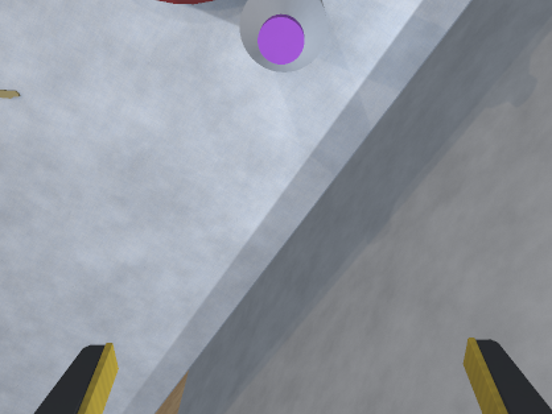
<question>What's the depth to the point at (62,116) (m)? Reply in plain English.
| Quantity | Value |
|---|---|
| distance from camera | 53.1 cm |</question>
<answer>The depth is 0.531 m.</answer>
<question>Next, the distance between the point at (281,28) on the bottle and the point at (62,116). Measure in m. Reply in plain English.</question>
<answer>It comes to 0.298 m.</answer>
